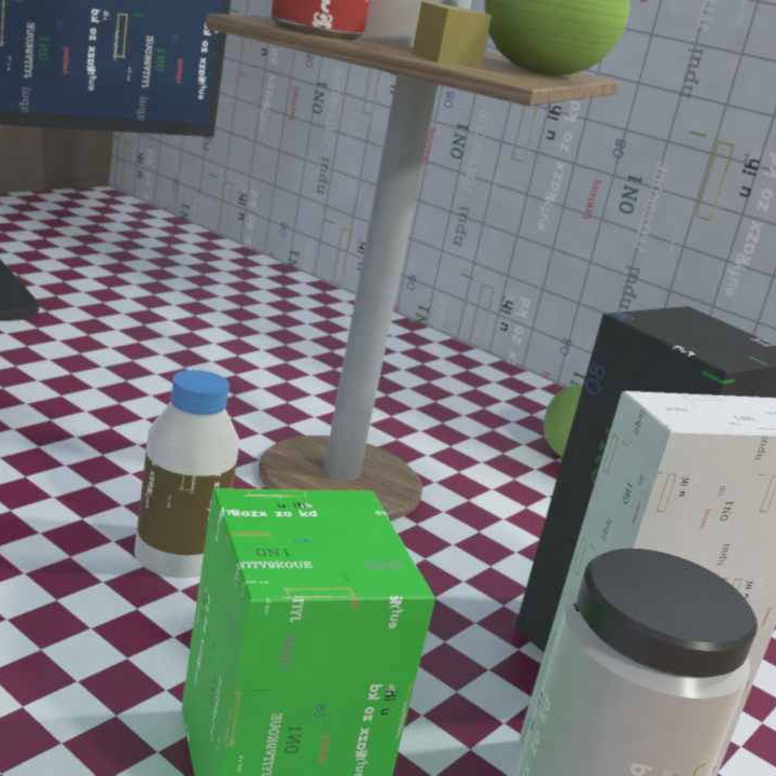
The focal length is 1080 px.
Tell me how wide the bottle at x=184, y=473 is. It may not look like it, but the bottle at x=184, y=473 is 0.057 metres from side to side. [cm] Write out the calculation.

Physical size = 5.7 cm (as stated)
Answer: 5.7 cm
